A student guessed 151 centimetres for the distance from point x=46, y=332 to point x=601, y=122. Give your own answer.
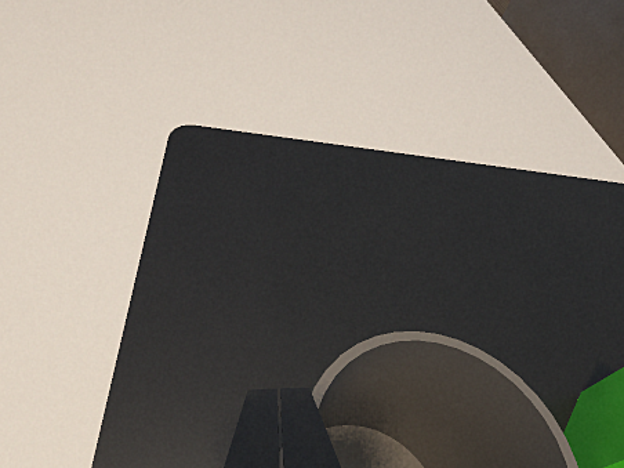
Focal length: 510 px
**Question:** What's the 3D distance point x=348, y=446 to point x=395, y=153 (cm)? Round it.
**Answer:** Around 19 centimetres

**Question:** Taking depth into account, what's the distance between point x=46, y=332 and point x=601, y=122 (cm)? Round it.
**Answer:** Around 175 centimetres

